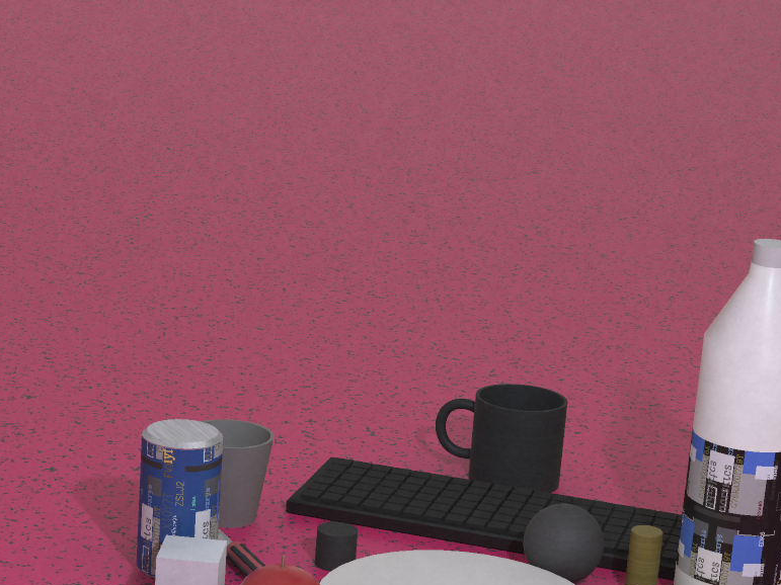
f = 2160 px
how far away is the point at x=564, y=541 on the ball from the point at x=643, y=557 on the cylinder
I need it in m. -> 0.07
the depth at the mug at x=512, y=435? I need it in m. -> 1.99
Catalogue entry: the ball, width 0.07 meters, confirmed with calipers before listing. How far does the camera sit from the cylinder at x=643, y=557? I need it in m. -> 1.89
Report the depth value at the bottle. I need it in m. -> 1.8
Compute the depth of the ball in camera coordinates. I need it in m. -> 1.9
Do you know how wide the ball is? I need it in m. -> 0.07
